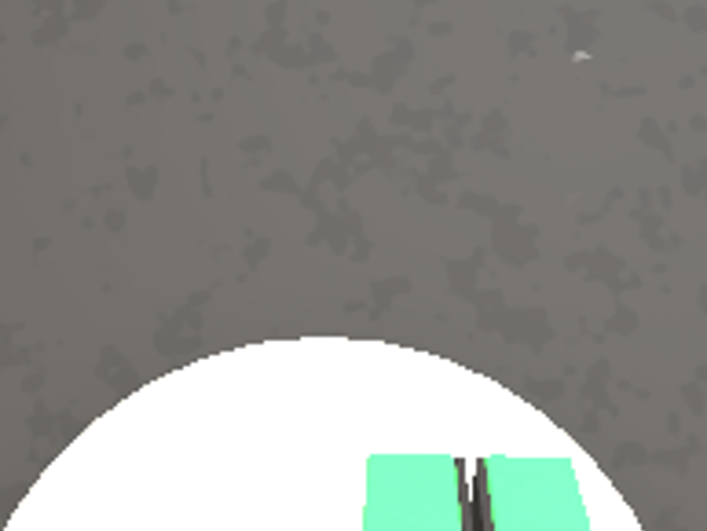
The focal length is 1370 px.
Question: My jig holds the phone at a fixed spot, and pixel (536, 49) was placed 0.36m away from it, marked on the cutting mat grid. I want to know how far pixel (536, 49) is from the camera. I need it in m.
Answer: The scene depth at pixel (536, 49) is 0.36m.

